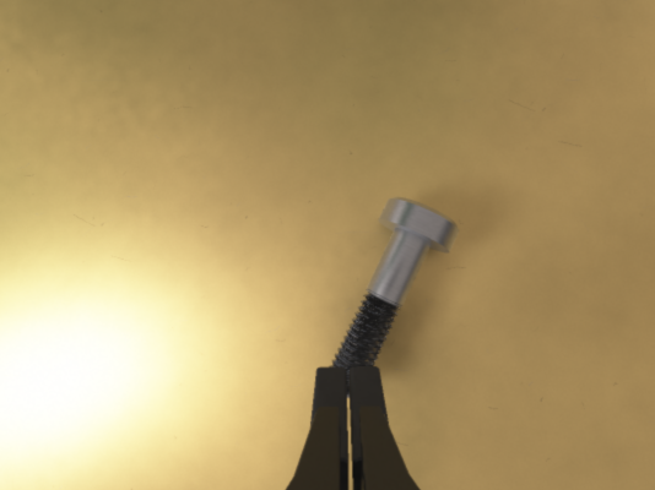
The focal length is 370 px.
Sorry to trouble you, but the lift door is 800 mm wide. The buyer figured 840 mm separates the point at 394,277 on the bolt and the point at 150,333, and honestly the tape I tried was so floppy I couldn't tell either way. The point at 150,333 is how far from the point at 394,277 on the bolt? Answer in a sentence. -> The point at 394,277 on the bolt and the point at 150,333 are 142 mm apart.
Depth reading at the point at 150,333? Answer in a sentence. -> Measured from the camera, the point at 150,333 is 215 mm away.
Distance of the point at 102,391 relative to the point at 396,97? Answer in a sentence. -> The direct distance between the point at 396,97 and the point at 102,391 works out to 233 mm.
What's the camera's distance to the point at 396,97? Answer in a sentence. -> Seen from the camera, the point at 396,97 lies at a depth of 206 mm.
